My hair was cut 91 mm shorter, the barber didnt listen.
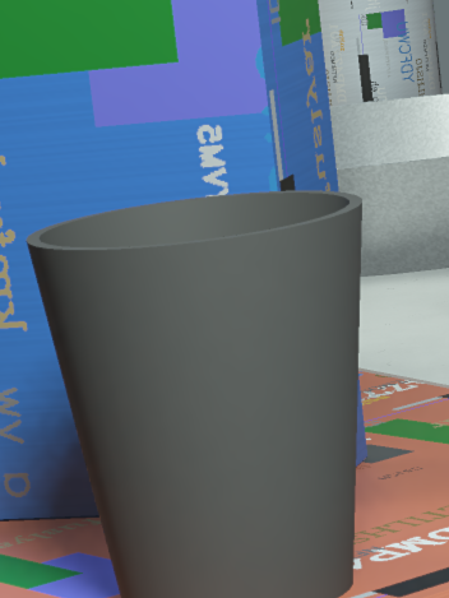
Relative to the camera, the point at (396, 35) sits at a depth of 1381 mm.
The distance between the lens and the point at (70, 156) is 803 mm.
